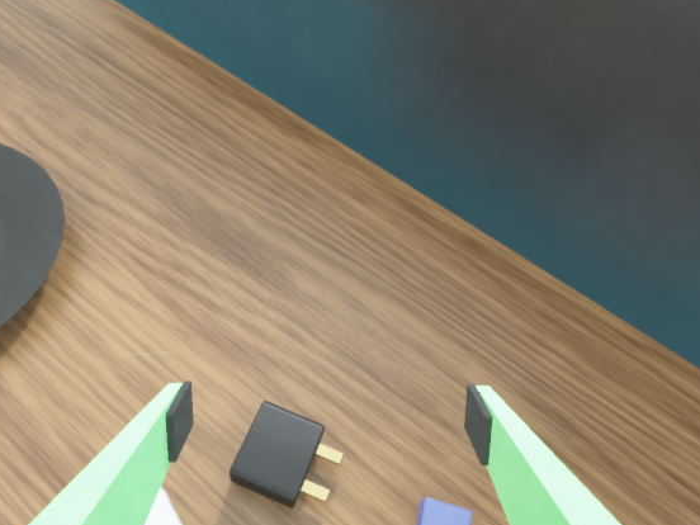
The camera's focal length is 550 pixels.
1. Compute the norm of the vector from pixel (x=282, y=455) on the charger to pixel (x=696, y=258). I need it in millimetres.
421 millimetres
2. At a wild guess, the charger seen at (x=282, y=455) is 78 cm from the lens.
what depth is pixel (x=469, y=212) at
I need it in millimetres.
647 millimetres
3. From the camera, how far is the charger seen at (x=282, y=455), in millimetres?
309 millimetres
